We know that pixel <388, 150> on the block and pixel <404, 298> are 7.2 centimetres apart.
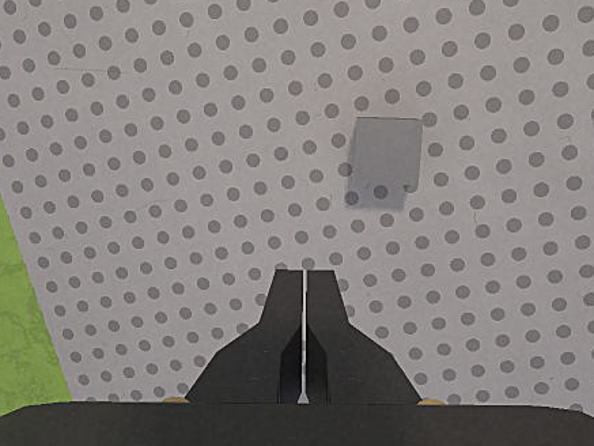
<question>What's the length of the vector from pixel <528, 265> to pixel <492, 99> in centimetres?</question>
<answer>7.1 centimetres</answer>
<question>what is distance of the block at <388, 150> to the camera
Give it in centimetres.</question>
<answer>15.8 centimetres</answer>
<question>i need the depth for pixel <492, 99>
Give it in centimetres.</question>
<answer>17 centimetres</answer>
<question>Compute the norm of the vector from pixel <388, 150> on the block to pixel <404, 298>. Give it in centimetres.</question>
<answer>7.2 centimetres</answer>
